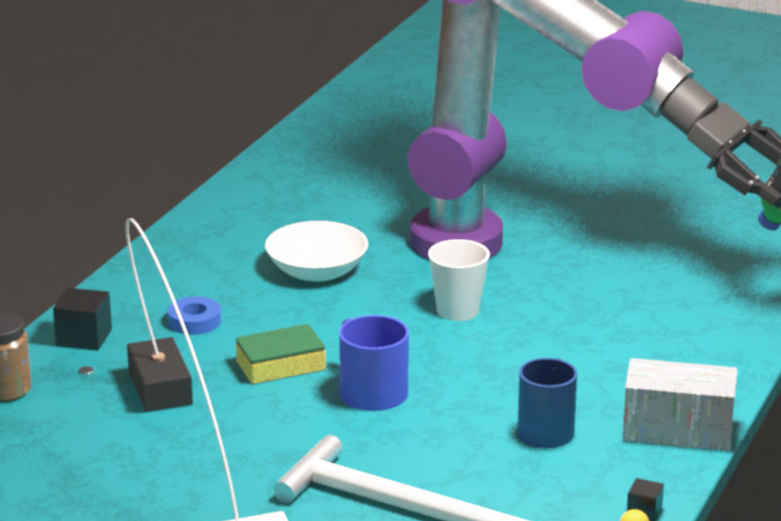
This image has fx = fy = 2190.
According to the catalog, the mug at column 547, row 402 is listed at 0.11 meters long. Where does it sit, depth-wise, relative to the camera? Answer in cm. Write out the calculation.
Real size ~ 11.0 cm (from the question)
Endpoints: (544, 447), (549, 358)
Size in the image = sqrt((549 - 544)**2 + (447 - 358)**2) = 89 px
Depth = focal length * real size / size in the image = 2190 * 11.0 / 89 = 270.7 cm
